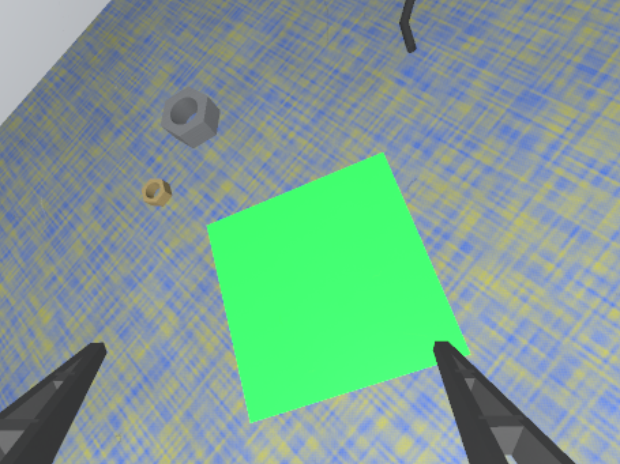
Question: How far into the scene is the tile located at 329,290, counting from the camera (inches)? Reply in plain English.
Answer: Maybe 6.4 in.

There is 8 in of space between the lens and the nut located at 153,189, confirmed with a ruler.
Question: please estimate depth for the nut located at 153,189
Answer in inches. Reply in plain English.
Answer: It's 8 in away.

